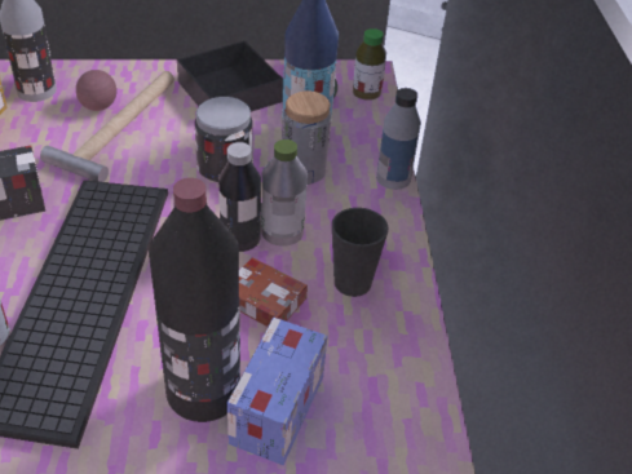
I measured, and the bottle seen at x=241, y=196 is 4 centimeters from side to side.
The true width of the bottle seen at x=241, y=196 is 4 centimeters.
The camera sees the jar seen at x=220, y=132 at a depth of 89 centimeters.
